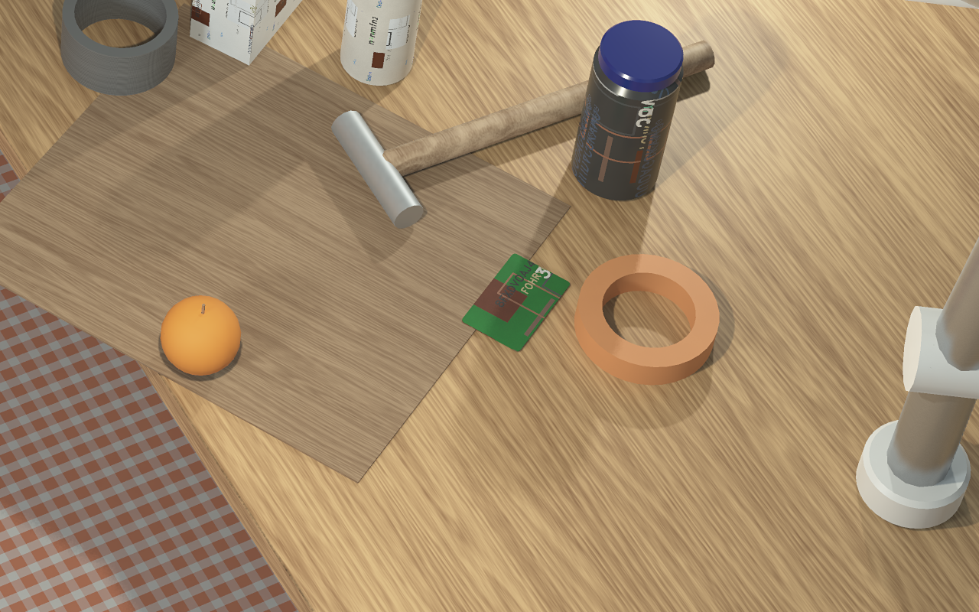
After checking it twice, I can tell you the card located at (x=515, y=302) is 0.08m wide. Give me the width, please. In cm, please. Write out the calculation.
Real size = 8.0 cm, as given
There's nothing to calculate: the width is 8.0 cm.
